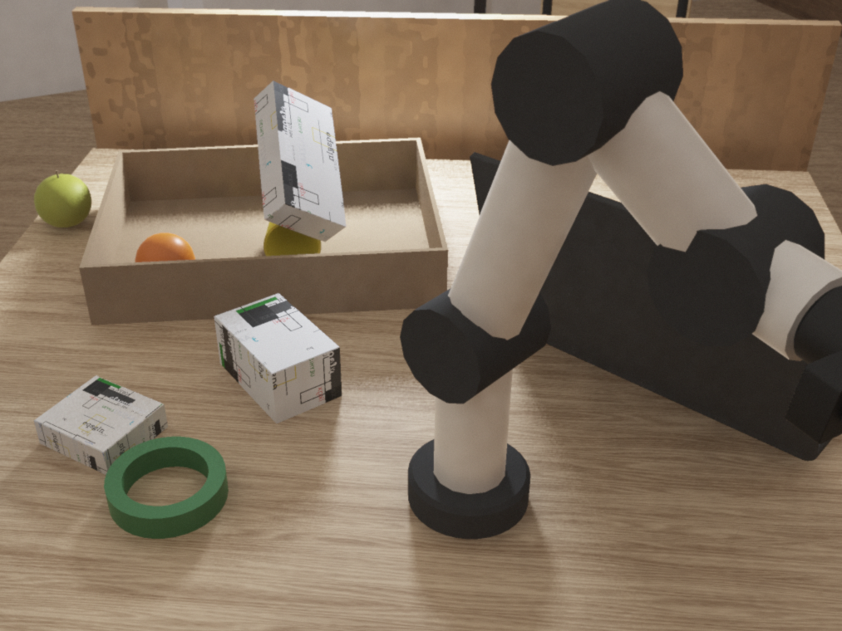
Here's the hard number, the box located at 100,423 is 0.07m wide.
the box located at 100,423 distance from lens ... 0.73m
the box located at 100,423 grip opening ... 0.07m
